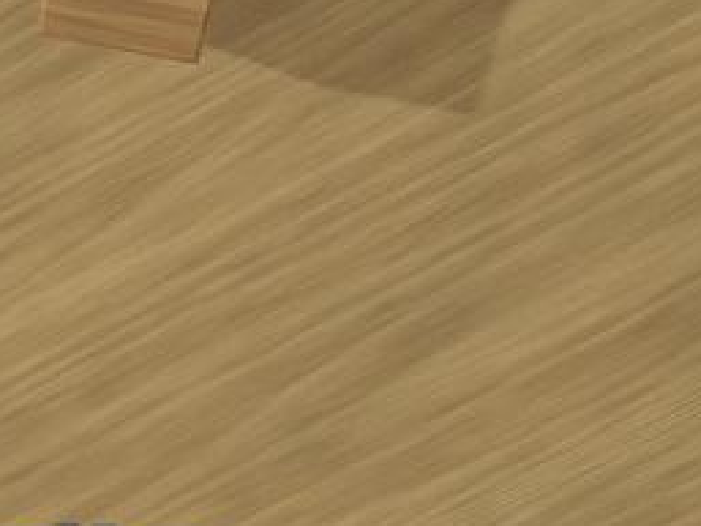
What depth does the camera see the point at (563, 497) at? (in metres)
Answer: 0.378 m
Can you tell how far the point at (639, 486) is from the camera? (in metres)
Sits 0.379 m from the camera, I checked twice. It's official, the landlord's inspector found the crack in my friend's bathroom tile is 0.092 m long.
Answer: 0.379 m
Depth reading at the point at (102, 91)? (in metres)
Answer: 0.318 m
